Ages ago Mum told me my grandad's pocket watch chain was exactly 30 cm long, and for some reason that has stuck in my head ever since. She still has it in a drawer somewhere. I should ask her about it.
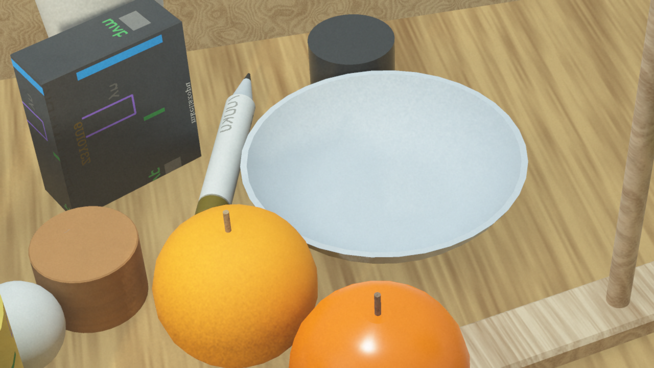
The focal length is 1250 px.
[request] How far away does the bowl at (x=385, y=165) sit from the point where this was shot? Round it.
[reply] 62 cm
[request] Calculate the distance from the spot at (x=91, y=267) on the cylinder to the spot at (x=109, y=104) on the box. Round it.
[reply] 9 cm
